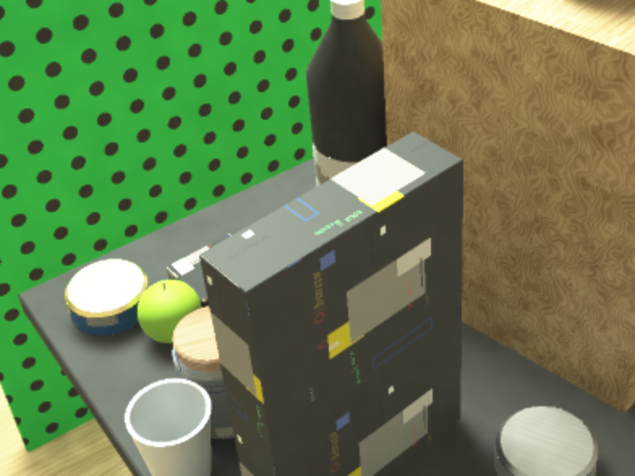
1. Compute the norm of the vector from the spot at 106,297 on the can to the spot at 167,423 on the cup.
7.4 inches
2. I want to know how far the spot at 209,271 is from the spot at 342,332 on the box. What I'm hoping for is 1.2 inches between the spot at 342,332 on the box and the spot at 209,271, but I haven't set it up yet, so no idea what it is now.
4.7 inches
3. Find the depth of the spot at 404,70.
36 inches
